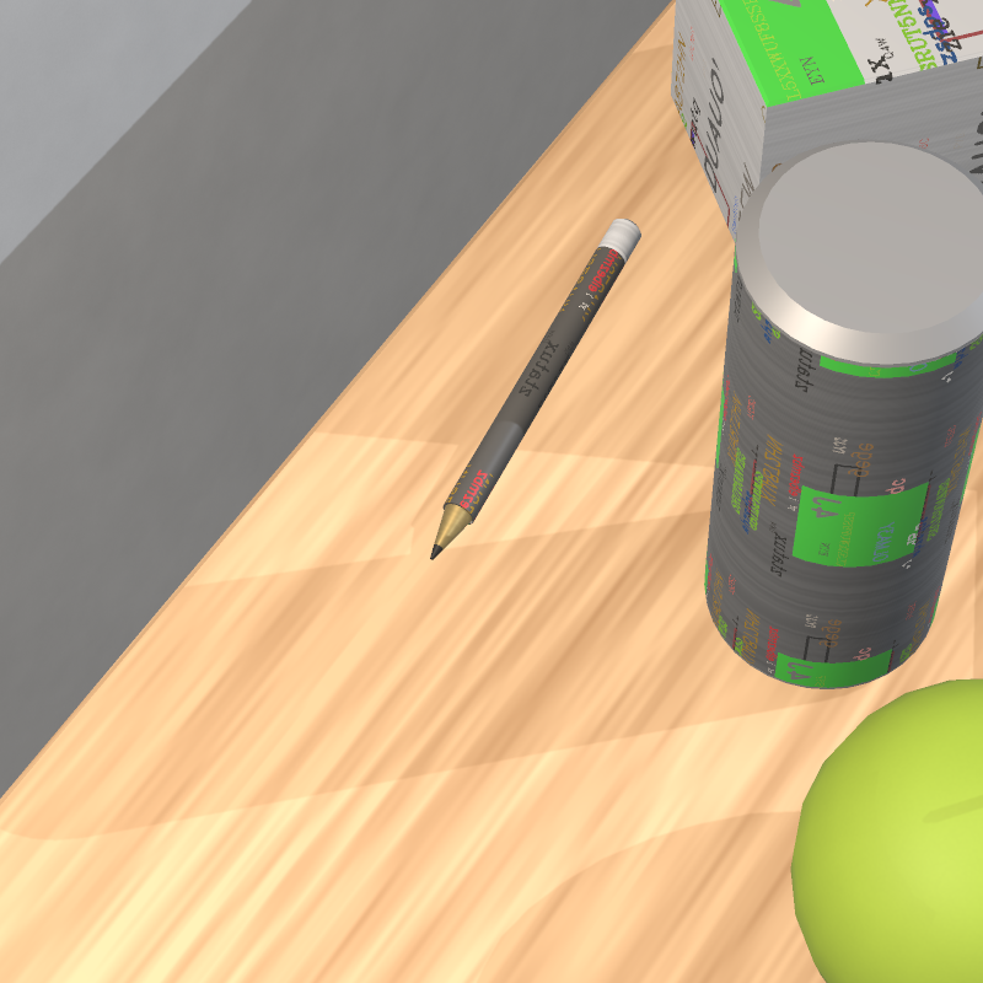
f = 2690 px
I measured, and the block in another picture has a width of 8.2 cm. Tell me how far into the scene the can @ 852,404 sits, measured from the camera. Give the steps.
Real size ≈ 5.2 cm
Opposite edges: (722, 384), (976, 443)
Size in pixels = √((976 − 722)² + (443 − 384)²) = 261 px
Depth = focal length × real size ÷ size in pixels = 2690 × 5.2 ÷ 261 = 53.6 cm
